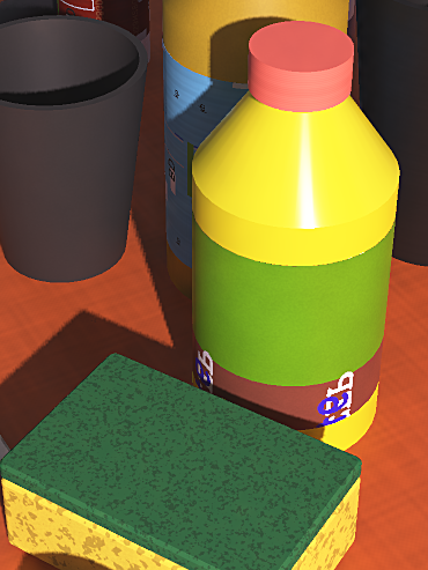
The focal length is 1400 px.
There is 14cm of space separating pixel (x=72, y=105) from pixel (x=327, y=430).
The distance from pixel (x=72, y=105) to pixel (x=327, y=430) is 14cm.
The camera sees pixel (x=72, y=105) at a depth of 48cm.
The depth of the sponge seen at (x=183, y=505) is 40cm.
